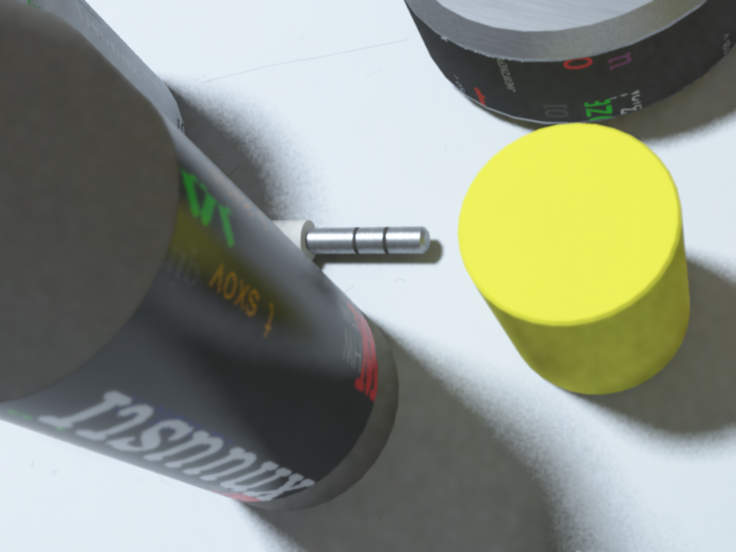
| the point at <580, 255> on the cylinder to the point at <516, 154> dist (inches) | 1 |
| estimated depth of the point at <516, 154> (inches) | 7 |
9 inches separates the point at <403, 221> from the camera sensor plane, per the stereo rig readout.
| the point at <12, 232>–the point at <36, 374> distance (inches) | 1 |
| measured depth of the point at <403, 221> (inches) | 9 |
